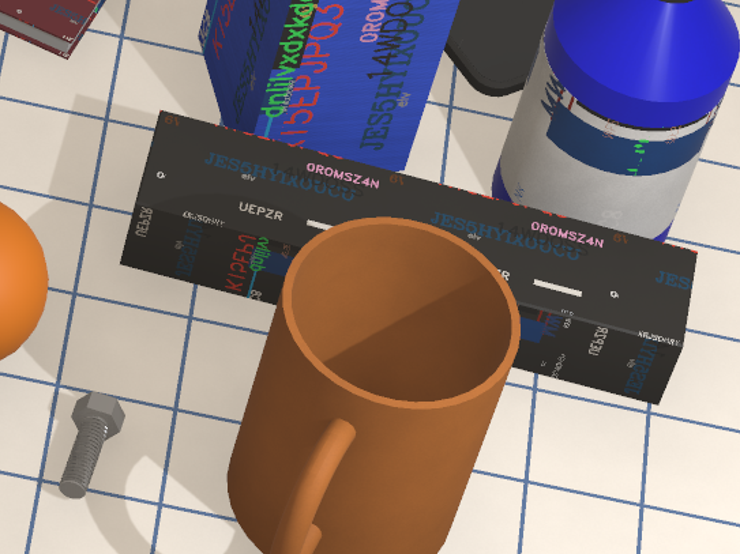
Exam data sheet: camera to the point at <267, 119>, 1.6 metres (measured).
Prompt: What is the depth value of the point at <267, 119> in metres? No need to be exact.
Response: 1.6 metres, going by the figure you gave.

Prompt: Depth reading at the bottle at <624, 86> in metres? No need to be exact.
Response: The camera is 1.6 metres from the bottle at <624, 86>.

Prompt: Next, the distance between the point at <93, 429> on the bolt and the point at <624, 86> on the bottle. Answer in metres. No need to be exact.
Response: It comes to 0.2 metres.

